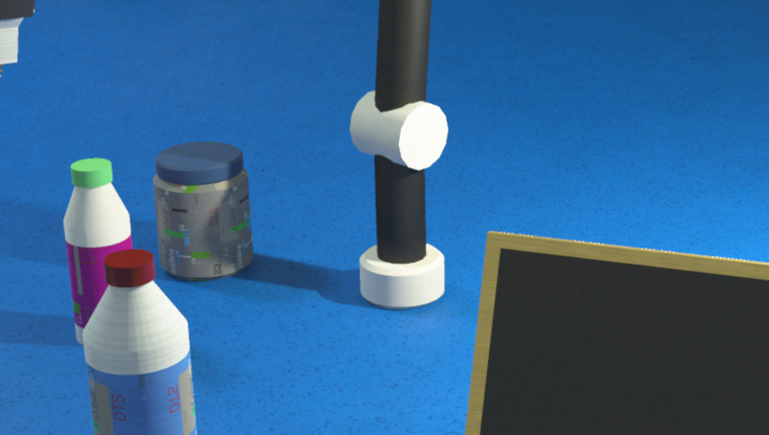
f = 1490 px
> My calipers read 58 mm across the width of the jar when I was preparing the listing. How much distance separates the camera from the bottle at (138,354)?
663 mm
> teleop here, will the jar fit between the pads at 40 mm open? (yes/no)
No
